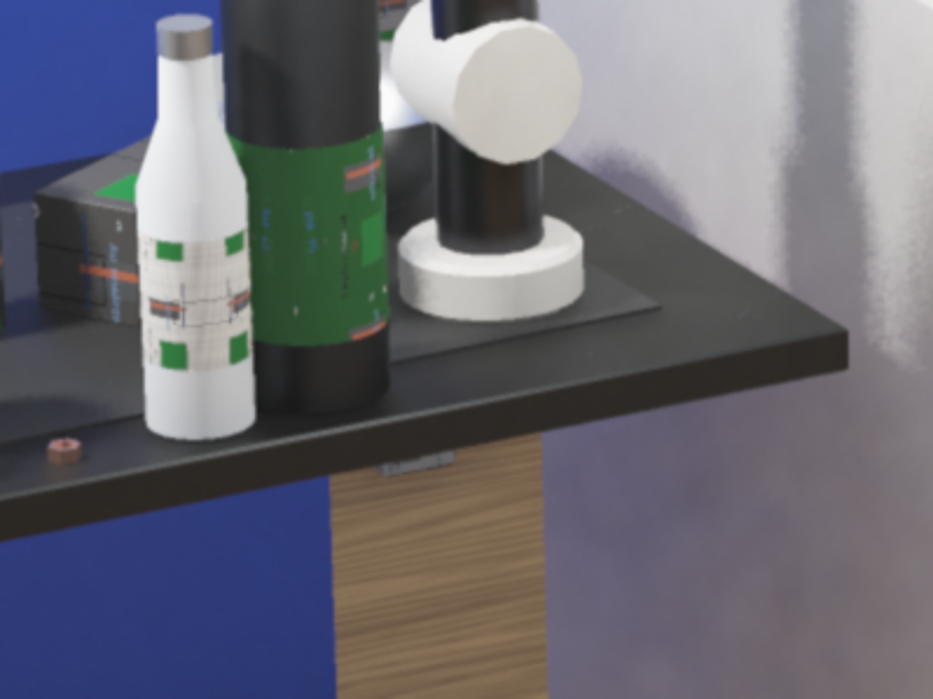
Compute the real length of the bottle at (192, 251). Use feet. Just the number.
0.8
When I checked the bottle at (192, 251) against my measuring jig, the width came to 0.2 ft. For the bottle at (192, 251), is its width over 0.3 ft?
nope
